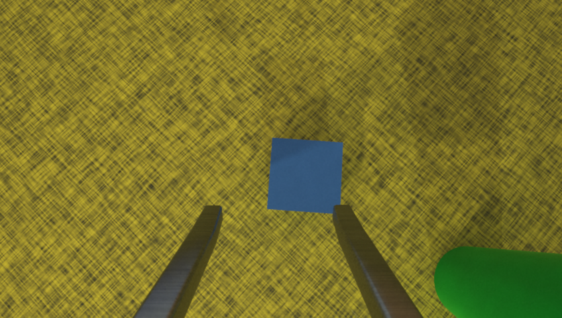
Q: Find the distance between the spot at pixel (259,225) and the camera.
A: ~8.7 in
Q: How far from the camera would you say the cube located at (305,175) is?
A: ~7.2 in
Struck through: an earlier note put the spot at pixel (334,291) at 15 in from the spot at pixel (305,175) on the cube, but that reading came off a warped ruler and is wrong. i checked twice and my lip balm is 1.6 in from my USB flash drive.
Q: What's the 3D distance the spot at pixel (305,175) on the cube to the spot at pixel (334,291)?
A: ~3.7 in
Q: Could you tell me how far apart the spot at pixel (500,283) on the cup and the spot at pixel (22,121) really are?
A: ~13 in
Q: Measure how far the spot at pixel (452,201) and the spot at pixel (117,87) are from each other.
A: ~10.7 in
